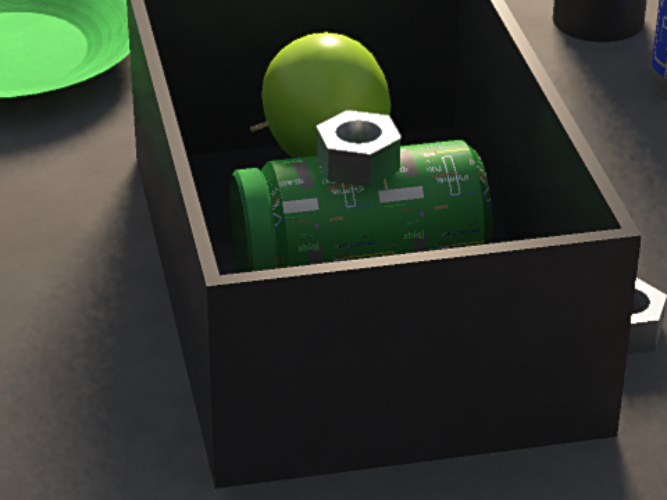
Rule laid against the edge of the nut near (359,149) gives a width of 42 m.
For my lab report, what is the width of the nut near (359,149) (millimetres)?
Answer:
That 42 m doesn't fit this picture. I'd estimate 42 millimetres.
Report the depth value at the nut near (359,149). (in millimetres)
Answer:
About 1012 millimetres.
